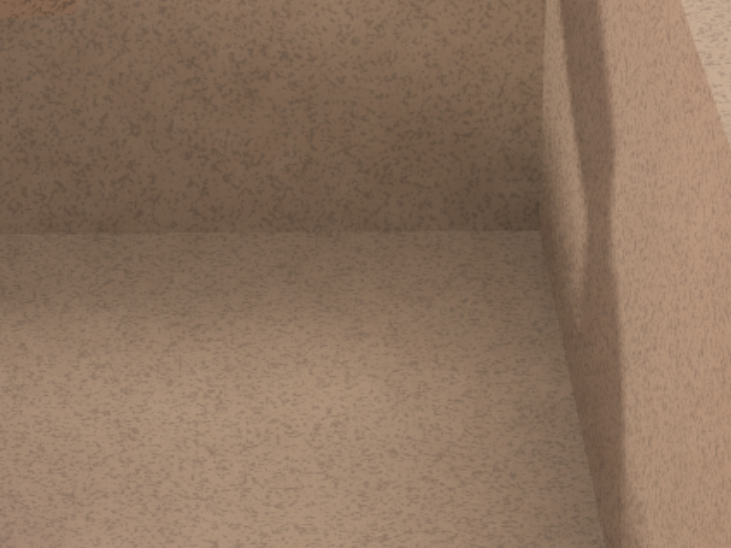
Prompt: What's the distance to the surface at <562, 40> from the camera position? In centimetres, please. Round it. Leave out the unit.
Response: 106

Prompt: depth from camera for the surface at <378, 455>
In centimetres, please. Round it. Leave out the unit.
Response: 101

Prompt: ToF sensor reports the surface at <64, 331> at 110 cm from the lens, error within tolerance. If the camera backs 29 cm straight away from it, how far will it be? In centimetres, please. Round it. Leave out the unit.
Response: 139

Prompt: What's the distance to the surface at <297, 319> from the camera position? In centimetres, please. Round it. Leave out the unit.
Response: 111

